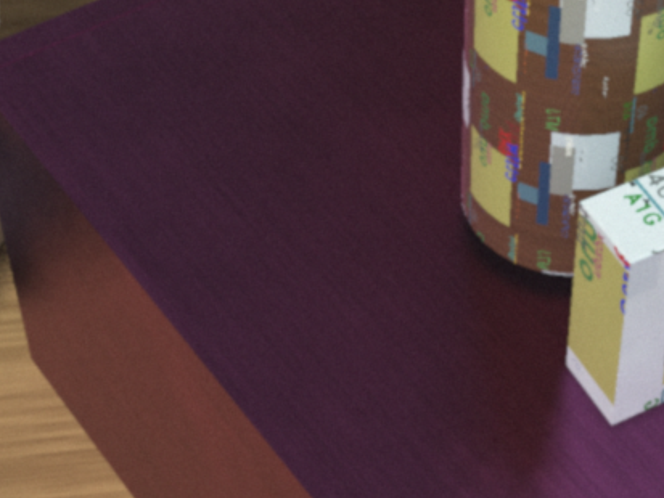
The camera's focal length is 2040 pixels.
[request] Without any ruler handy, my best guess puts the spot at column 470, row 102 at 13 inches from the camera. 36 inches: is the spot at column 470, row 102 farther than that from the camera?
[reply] No
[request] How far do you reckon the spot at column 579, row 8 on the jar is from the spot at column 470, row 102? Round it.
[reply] Approx. 3 inches
